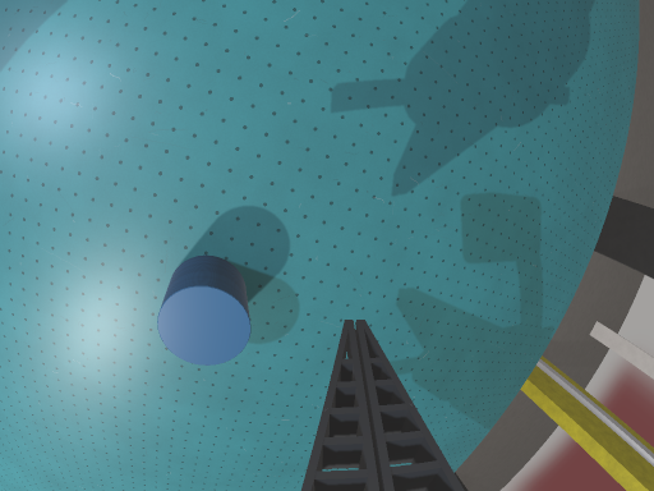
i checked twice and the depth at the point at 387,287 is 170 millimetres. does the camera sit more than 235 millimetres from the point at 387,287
no

